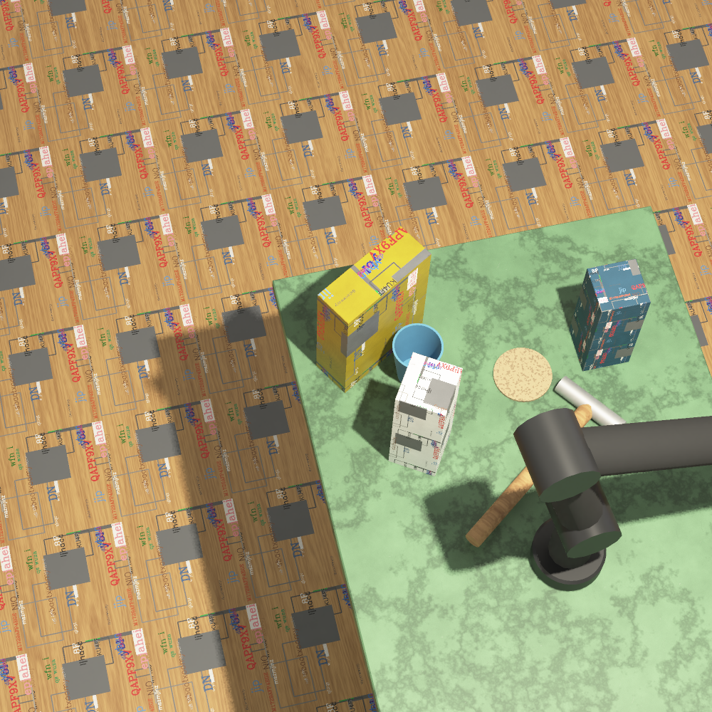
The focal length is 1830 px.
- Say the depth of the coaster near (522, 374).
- ~2.66 metres.
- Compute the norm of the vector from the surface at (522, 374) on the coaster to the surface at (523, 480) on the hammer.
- ~0.18 metres.
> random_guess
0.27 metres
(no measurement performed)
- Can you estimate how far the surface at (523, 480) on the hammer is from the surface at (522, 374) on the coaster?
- ~0.18 metres.
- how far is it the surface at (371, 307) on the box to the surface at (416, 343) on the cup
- ~0.19 metres.
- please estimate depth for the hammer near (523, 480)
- ~2.57 metres.
